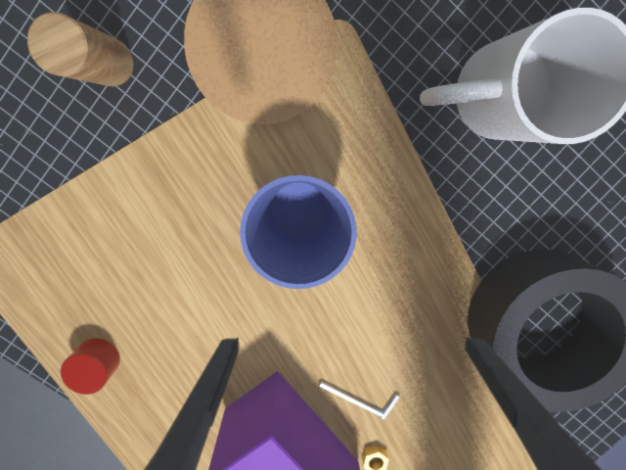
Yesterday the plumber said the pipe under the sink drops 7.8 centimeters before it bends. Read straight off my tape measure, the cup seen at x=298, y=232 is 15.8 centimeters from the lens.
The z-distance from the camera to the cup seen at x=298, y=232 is 15.8 centimeters.
